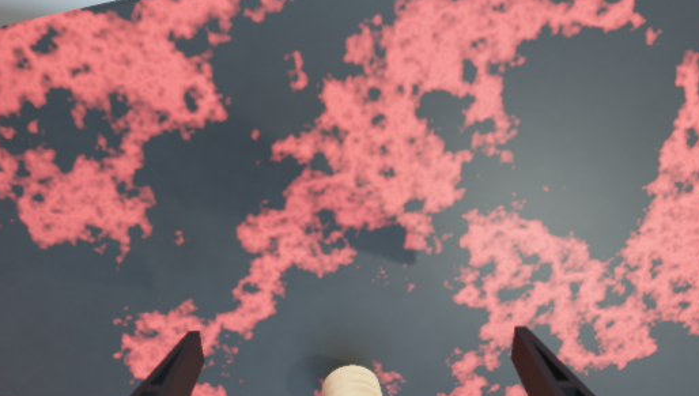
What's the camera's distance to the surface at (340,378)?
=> 7.4 inches
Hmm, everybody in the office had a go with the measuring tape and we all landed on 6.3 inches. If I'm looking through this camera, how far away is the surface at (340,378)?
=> 6.3 inches
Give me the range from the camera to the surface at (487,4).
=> 5.4 inches
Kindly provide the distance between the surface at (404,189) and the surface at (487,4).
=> 2.3 inches
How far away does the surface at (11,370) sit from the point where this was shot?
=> 6 inches
